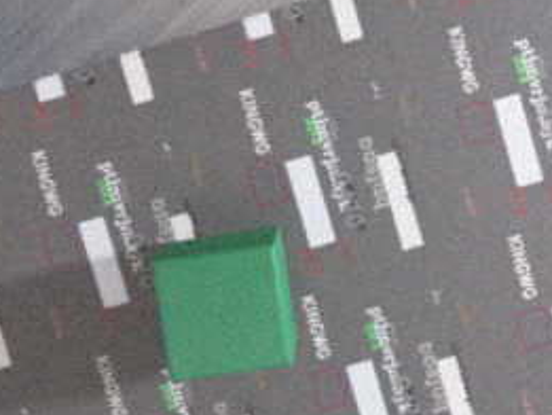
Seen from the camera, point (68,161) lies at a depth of 0.33 m.
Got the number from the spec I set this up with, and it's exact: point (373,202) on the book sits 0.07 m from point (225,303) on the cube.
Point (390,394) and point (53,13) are 0.19 m apart.
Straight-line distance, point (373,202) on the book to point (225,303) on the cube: 0.07 m.
